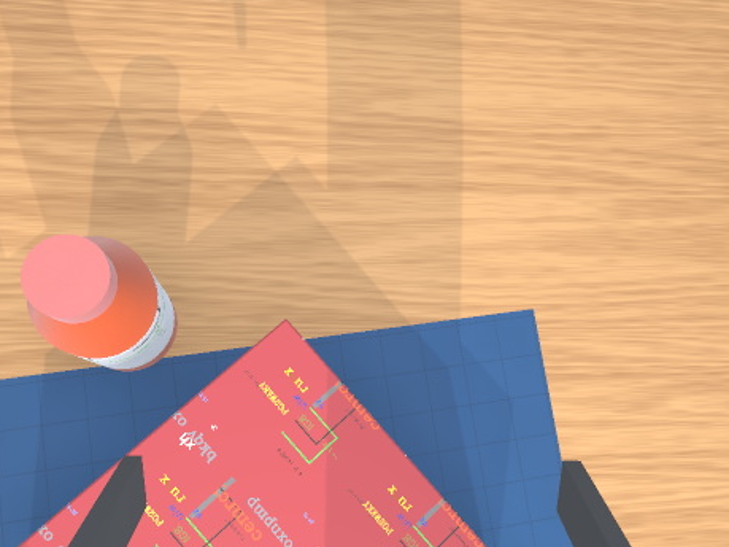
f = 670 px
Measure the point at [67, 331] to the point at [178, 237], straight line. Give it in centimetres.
The straight-line distance between the point at [67, 331] and the point at [178, 237] is 12.1cm.
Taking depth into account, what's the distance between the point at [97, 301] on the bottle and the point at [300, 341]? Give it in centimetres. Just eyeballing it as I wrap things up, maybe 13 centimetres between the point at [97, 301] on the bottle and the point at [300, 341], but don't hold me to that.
In the real scene, the point at [97, 301] on the bottle and the point at [300, 341] are separated by 7.7cm, point to point.
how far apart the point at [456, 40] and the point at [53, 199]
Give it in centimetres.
Measured in 3D, the distance from the point at [456, 40] to the point at [53, 199] is 25cm.
